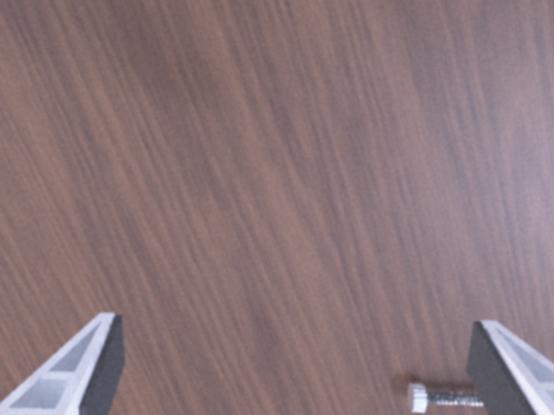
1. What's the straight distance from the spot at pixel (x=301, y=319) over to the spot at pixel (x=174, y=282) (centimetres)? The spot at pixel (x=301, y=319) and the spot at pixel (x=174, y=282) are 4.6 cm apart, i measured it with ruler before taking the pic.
As the crow flies, the spot at pixel (x=301, y=319) to the spot at pixel (x=174, y=282) is 4.6 cm.
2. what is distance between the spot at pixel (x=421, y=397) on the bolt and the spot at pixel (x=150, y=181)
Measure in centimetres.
In the real scene, the spot at pixel (x=421, y=397) on the bolt and the spot at pixel (x=150, y=181) are separated by 12 cm, point to point.
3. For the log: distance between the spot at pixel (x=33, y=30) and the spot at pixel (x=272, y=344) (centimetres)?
Measured point to point, the spot at pixel (x=33, y=30) and the spot at pixel (x=272, y=344) are 13.1 cm apart.
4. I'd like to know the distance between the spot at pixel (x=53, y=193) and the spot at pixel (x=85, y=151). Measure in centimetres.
The direct distance between the spot at pixel (x=53, y=193) and the spot at pixel (x=85, y=151) works out to 1.9 cm.
